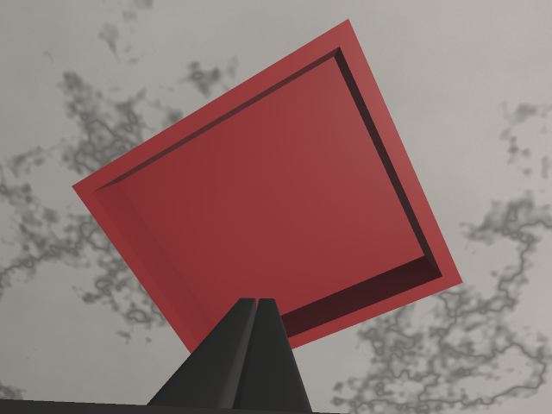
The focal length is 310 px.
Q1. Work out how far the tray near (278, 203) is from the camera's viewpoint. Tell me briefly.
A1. Approximately 6.6 inches.

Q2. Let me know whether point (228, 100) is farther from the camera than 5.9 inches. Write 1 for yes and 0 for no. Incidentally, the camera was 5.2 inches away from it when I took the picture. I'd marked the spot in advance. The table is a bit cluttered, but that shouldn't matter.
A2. 0.

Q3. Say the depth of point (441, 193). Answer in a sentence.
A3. It's 6.4 inches away.

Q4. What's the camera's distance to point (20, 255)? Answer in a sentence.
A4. The camera is 7.6 inches from point (20, 255).

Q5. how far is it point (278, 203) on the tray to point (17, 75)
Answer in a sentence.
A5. It comes to 5.9 inches.

